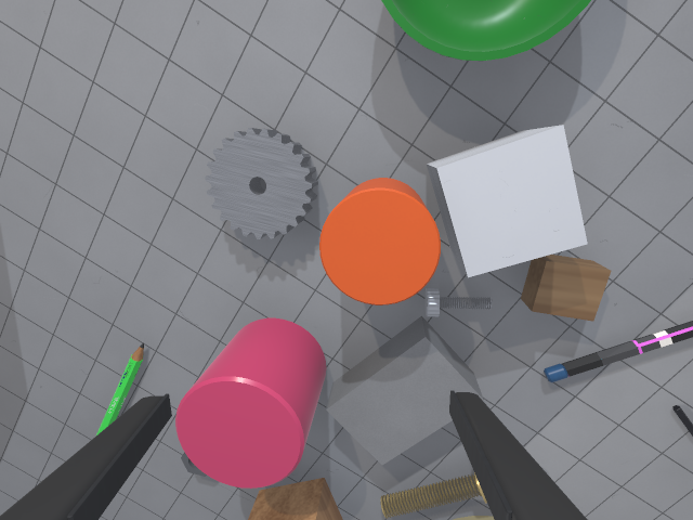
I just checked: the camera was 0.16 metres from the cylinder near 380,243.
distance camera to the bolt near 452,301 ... 0.218 metres
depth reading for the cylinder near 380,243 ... 0.16 metres
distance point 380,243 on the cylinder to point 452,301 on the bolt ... 0.08 metres
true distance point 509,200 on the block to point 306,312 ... 0.137 metres
